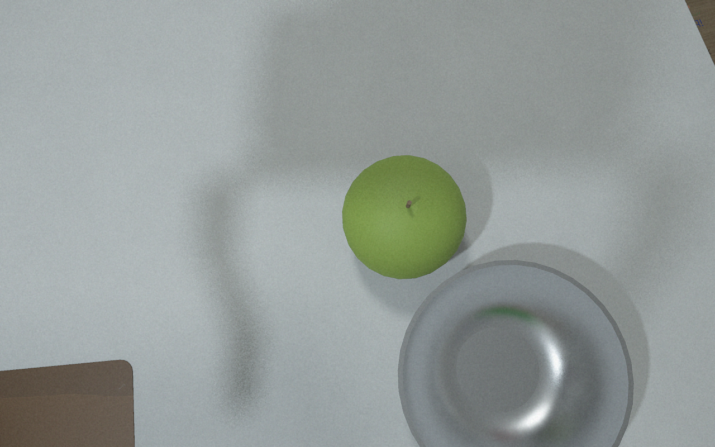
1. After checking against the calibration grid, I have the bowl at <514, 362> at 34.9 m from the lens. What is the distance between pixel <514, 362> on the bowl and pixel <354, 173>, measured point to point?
~16.6cm
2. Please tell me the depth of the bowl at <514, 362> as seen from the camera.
34.9 m can't be right. It looks like about 34.9cm.
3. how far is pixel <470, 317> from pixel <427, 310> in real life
~4.3cm
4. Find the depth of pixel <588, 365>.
~33.2cm
